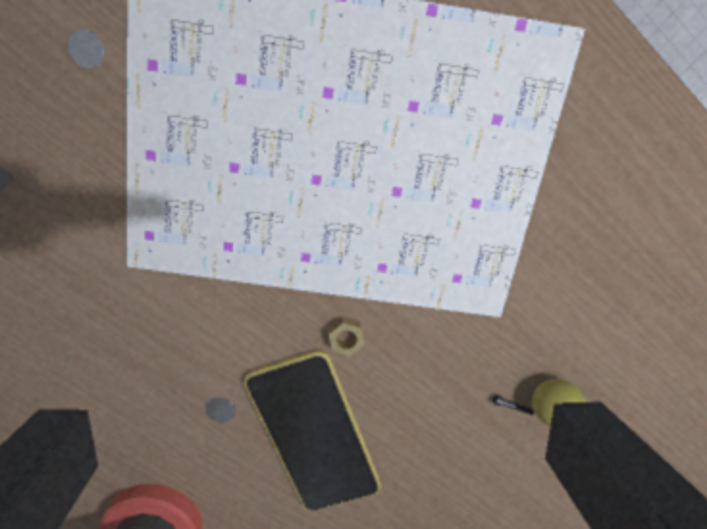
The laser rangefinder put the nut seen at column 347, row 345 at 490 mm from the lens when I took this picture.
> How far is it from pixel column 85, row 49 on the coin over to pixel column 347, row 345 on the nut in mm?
350 mm
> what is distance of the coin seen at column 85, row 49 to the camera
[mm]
400 mm
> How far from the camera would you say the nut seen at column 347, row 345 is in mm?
490 mm
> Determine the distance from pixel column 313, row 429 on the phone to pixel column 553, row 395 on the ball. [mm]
248 mm
